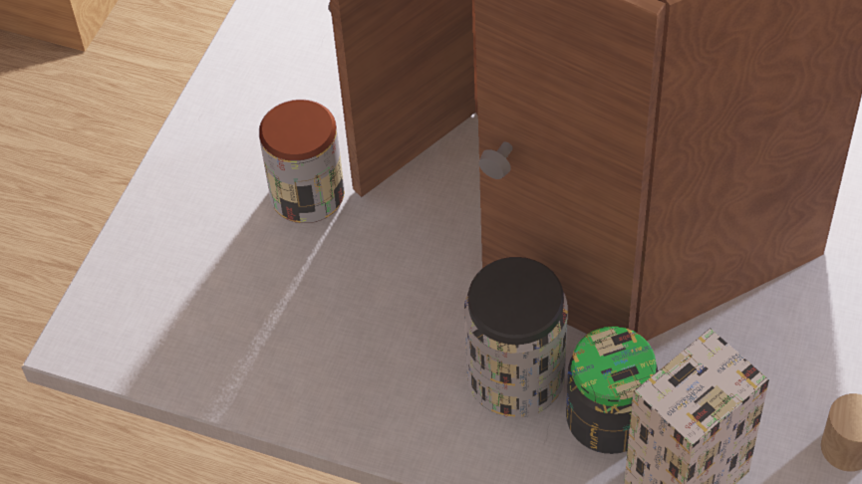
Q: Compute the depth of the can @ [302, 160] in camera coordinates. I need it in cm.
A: Approx. 164 centimeters
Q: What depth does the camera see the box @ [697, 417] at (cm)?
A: Approx. 140 centimeters
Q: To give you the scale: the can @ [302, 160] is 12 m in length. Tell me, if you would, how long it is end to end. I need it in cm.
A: 12 m can't be right. It looks like about 12 centimeters.
